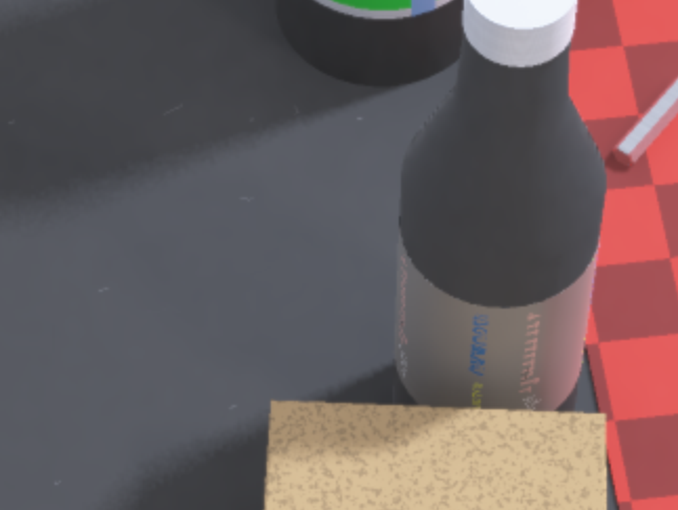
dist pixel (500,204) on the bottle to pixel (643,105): 223 mm
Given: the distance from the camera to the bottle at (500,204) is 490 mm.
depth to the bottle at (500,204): 490 mm
